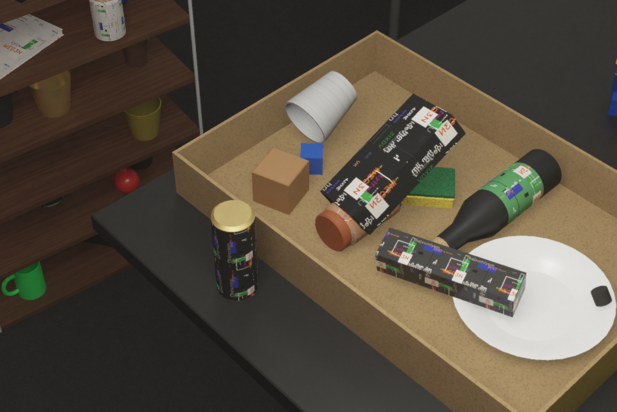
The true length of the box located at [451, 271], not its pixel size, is 0.6ft.
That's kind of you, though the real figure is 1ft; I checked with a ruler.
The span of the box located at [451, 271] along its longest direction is 1ft.
